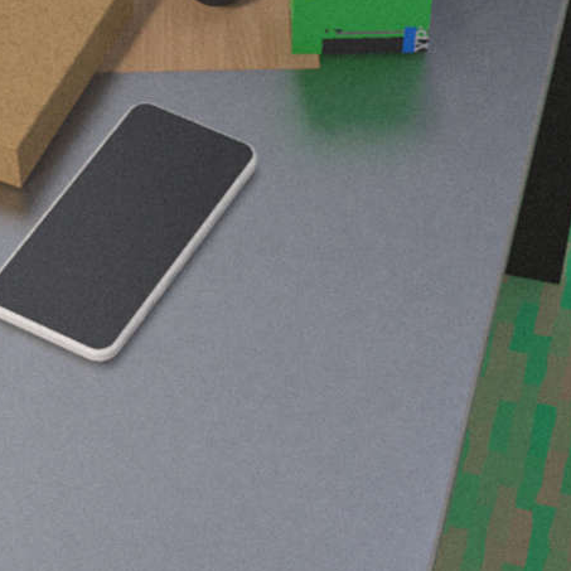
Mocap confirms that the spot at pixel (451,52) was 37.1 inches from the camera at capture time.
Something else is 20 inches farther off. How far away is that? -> 57.1 inches
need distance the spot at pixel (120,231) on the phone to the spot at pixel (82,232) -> 0.6 inches
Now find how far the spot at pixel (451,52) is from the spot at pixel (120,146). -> 5.6 inches
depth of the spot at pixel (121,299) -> 33.6 inches
